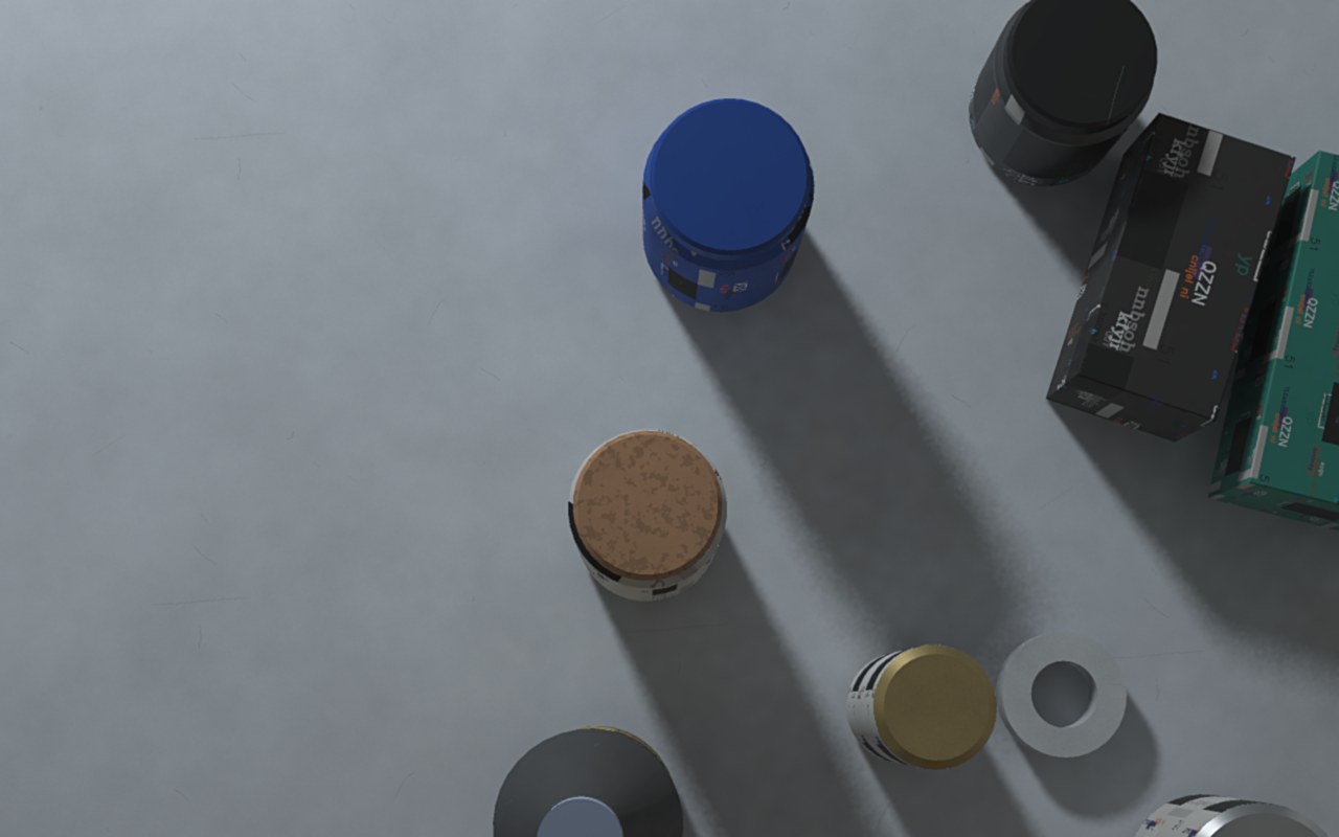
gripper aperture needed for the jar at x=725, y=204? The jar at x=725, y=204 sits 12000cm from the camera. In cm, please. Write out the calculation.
12000cm can't be right, so I'll go by the picture.
Distance from the camera ≈ 97.0 cm
Endpoints: (642, 205), (812, 205)
Size in the image = 812 - 642 = 170 px
Focal length ≈ 2180 px
Actual size = distance from the camera × size in the image / focal length = 97.0 × 170 / 2180 = 7.6 cm
